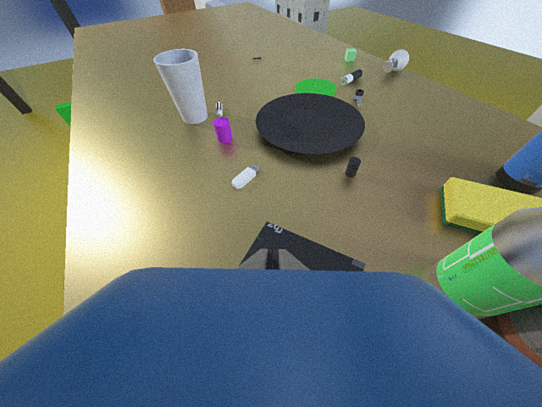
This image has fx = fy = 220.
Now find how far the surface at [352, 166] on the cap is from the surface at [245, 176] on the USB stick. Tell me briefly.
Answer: approx 16.3 cm
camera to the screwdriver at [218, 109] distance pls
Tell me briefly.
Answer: 44.6 cm or so.
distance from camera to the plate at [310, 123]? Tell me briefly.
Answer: 42.5 cm from the camera.
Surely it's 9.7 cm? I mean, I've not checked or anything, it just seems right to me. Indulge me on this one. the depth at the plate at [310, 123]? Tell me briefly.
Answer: Estimated at 42.5 cm.
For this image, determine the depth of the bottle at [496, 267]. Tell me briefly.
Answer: About 16.6 cm.
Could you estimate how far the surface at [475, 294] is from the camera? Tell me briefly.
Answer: Estimated at 19 cm.
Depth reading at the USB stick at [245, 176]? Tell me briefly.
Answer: The camera is 33.1 cm from the USB stick at [245, 176].
